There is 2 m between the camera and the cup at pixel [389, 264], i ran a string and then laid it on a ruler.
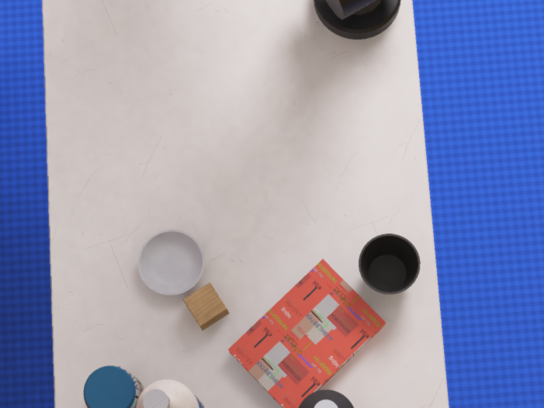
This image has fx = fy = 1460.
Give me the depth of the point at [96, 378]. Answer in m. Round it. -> 1.9
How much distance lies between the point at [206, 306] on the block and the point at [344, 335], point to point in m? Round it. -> 0.2
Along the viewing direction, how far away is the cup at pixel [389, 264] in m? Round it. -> 2
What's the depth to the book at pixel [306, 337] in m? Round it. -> 2
